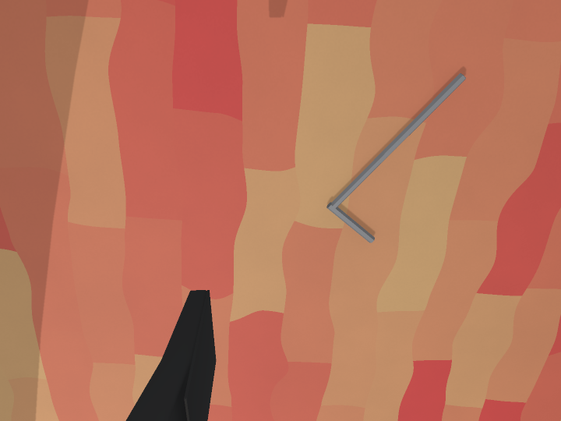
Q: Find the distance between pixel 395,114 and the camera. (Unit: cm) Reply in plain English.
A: Estimated at 16.8cm.
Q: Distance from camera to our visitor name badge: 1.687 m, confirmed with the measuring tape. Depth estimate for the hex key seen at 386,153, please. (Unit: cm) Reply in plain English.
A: It's 17.1cm away.
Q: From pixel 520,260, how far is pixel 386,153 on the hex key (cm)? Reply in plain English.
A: My estimate is 8.9cm.
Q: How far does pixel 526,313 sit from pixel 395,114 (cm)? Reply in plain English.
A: Estimated: 12.9cm.
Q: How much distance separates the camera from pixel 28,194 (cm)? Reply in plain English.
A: Estimated at 17.8cm.
